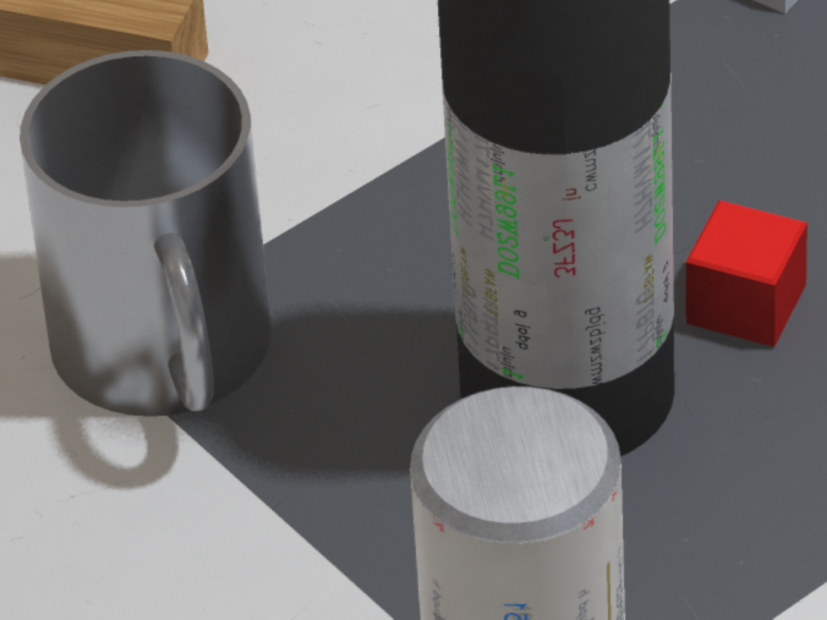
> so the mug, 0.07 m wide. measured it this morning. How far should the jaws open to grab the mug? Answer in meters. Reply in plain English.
Edge to edge, the mug spans 0.07 m.
